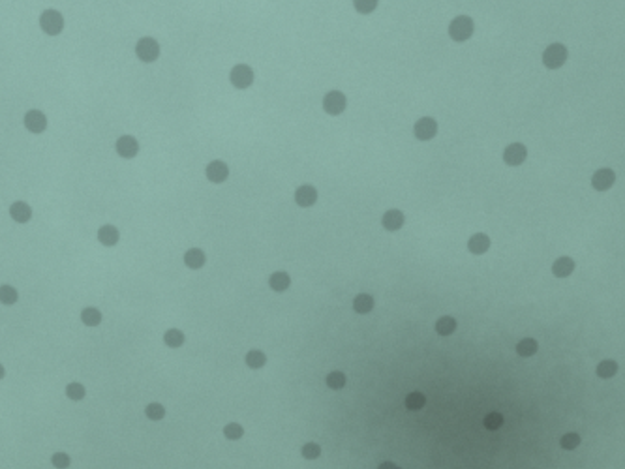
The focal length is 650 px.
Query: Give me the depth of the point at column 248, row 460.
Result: 19 cm
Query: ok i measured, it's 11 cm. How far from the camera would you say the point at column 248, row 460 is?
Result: 11 cm
